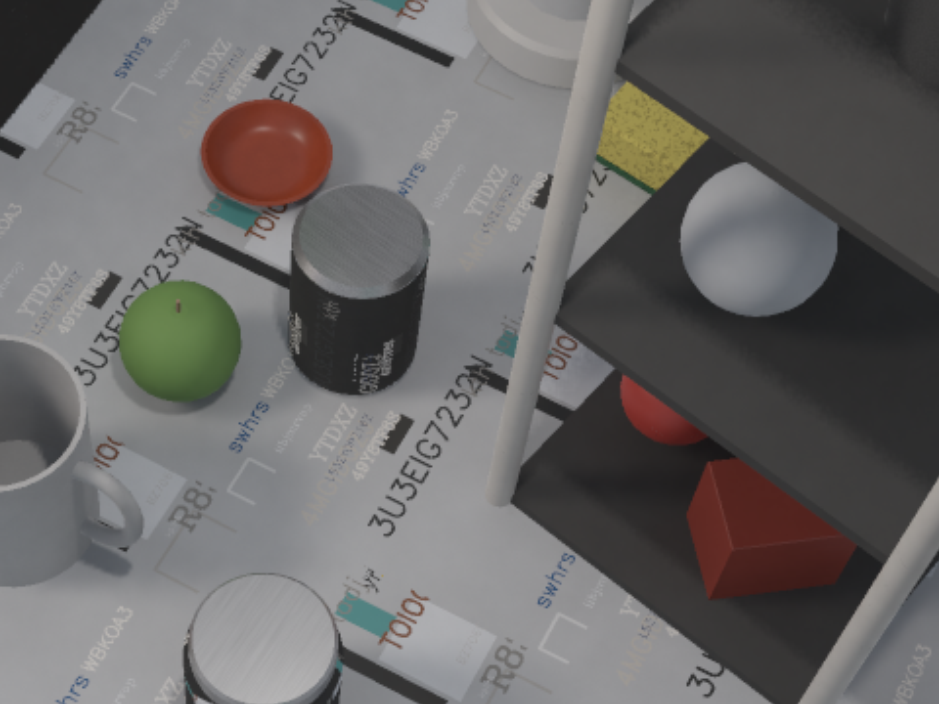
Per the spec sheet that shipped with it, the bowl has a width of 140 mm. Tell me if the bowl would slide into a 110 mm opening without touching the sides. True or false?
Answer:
False.
